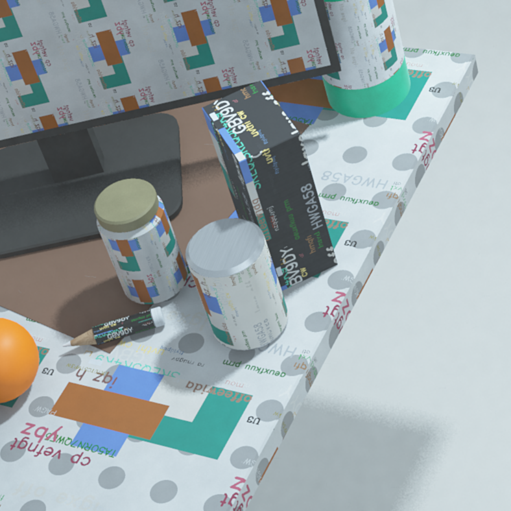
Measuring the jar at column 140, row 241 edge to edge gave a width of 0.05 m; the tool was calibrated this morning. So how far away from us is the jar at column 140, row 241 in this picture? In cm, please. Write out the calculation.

Real size ~ 5.0 cm, as given
Edge pixels: (109, 254), (172, 228)
Apparent size = sqrt((172 - 109)**2 + (254 - 228)**2) = 68 px
Focal length ~ 1750 px
Depth = focal length * real size / apparent size = 1750 * 5.0 / 68 = 128.7 cm
